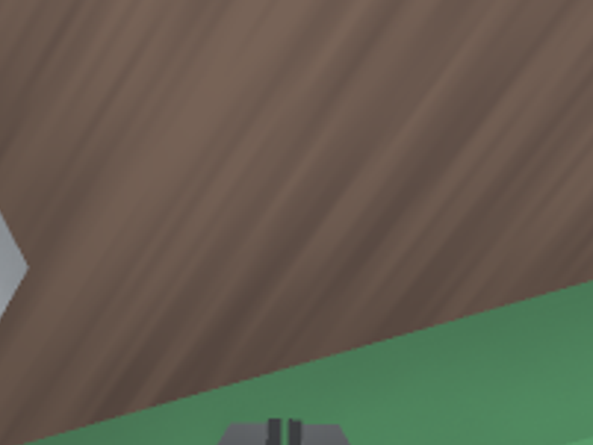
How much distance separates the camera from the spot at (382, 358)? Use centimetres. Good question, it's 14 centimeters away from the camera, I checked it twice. I'll go with the given 14 cm.
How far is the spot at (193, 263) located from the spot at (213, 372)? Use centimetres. I get 1.7 cm.
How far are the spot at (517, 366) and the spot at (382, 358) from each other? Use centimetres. I get 2 cm.
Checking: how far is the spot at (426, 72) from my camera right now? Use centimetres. The depth is 13.1 cm.
